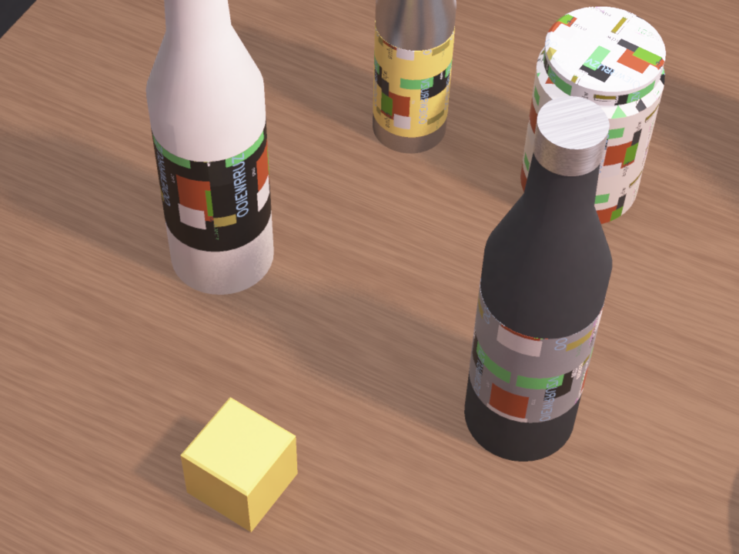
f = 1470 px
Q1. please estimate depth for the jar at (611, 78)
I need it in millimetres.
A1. ~786 mm

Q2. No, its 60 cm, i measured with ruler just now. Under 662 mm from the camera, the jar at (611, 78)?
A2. yes

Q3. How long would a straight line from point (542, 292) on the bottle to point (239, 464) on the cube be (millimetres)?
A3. ~136 mm

